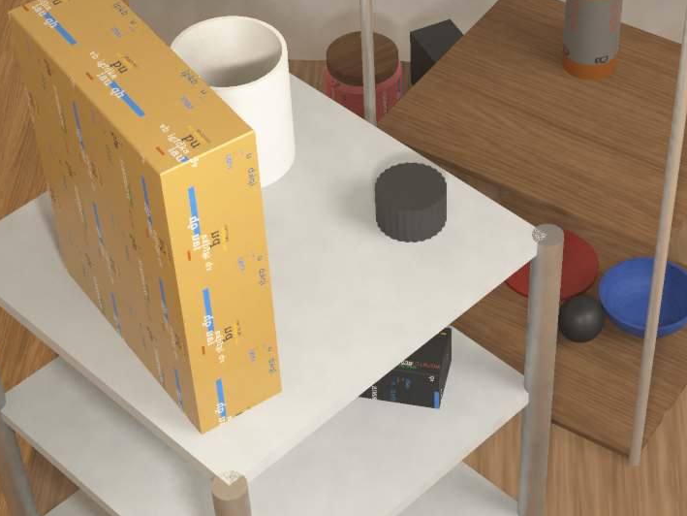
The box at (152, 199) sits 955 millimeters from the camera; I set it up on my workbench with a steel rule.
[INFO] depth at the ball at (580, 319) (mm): 1539
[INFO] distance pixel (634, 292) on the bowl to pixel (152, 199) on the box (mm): 756
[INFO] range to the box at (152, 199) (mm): 955
